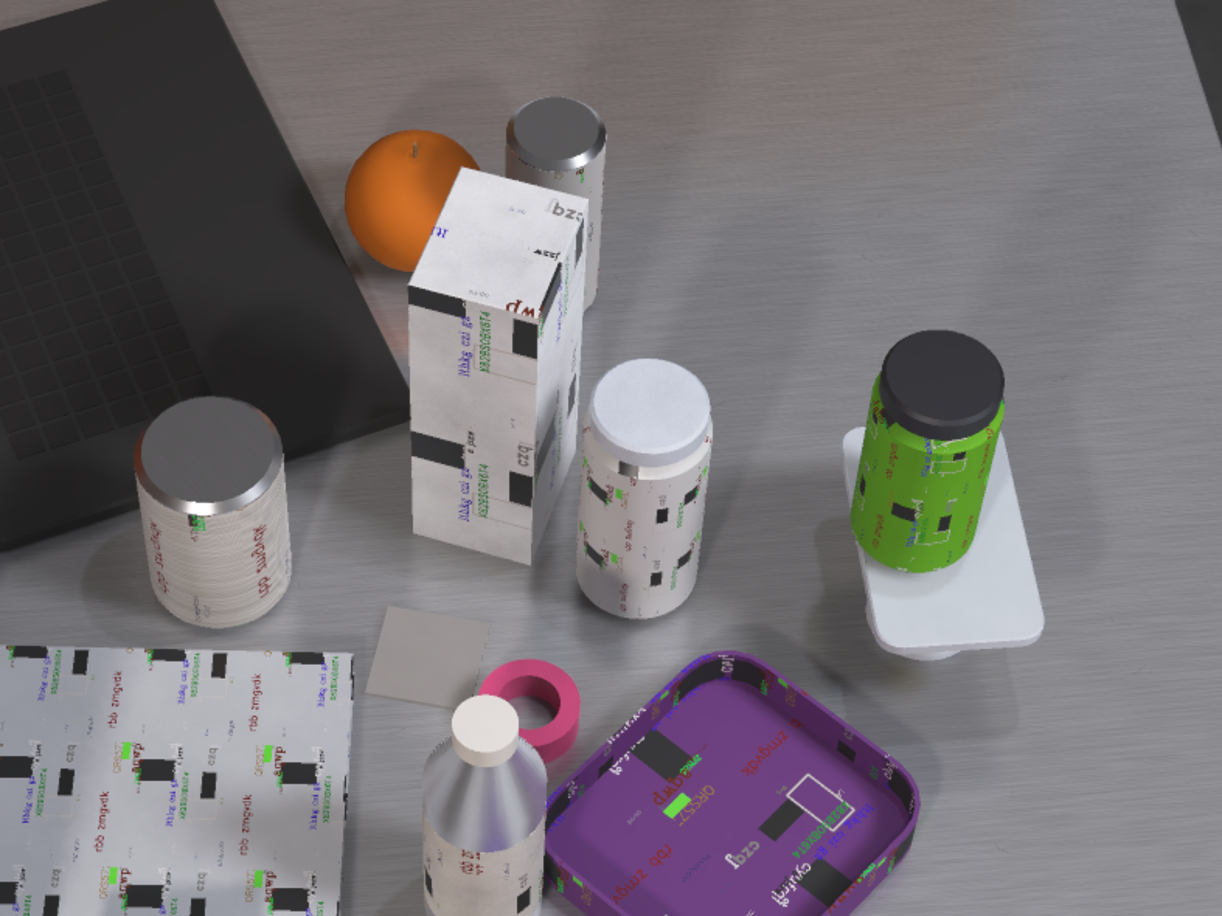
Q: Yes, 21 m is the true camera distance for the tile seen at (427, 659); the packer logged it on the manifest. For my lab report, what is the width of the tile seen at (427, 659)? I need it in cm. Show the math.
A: 21 m can't be right, so I'll go by the picture.
Depth: about 157.3 cm
Endpoints: (375, 649), (478, 667)
Size in the image = sqrt((478 - 375)^2 + (667 - 649)^2) = 105 px
Focal length: about 3050 px
True size = depth * size in the image / focal length = 157.3 * 105 / 3050 = 5.4 cm
